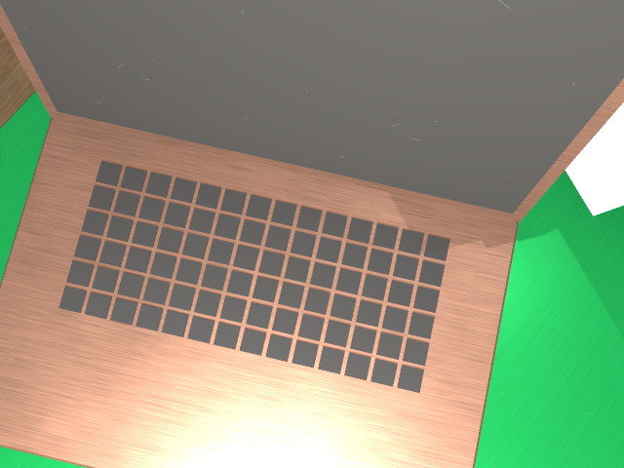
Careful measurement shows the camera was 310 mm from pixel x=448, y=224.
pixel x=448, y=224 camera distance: 310 mm
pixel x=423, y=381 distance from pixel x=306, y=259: 89 mm
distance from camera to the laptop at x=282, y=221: 310 mm
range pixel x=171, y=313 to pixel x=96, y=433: 72 mm
